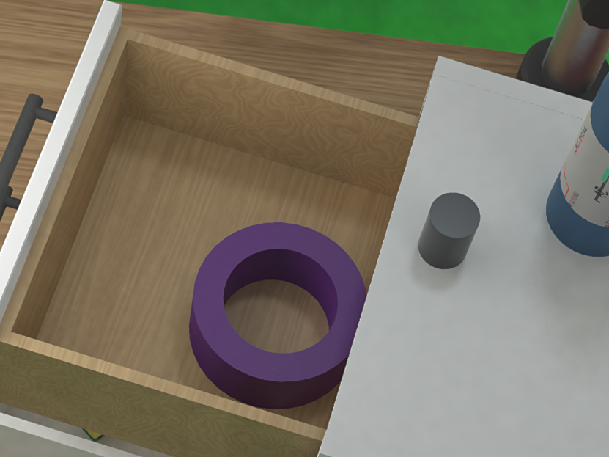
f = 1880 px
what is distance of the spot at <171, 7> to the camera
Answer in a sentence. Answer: The camera is 100.7 in from the spot at <171, 7>.
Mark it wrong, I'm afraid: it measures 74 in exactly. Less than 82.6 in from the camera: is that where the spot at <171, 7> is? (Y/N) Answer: Y
